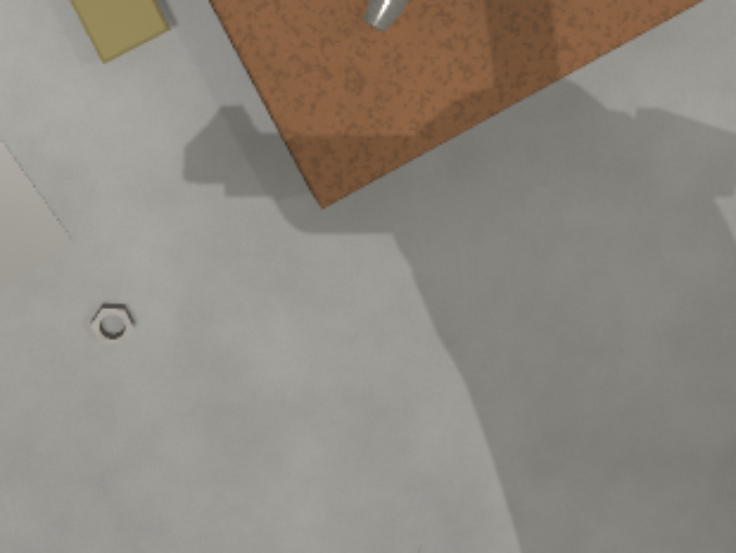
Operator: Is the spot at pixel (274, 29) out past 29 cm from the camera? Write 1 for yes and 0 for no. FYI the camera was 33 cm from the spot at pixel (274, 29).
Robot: 1
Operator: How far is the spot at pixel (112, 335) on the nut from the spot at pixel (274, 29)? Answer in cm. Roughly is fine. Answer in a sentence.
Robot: The spot at pixel (112, 335) on the nut and the spot at pixel (274, 29) are 12 cm apart.
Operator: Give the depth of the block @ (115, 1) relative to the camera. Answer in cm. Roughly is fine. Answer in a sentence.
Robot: The z-distance from the camera to the block @ (115, 1) is 33 cm.
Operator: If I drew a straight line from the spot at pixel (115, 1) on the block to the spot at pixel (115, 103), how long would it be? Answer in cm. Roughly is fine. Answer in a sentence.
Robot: The direct distance between the spot at pixel (115, 1) on the block and the spot at pixel (115, 103) works out to 4 cm.
